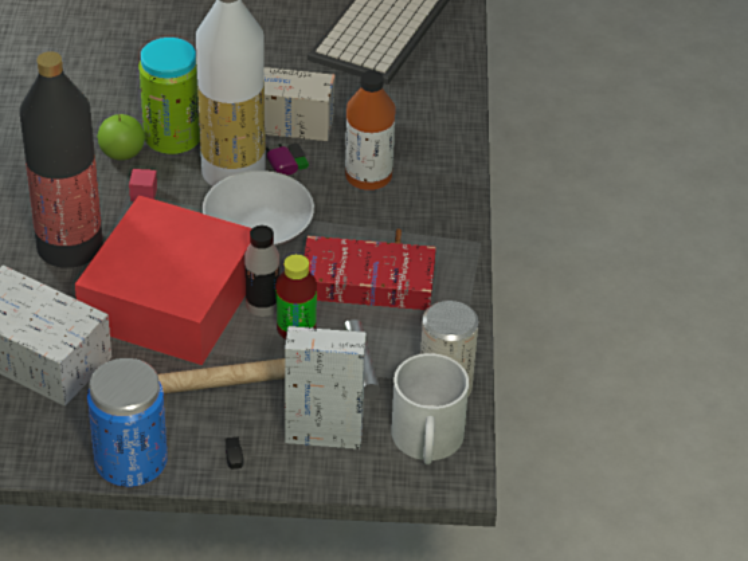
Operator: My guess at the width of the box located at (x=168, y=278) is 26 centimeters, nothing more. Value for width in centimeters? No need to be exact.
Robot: 19
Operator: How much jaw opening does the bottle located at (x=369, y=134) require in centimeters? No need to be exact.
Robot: 6
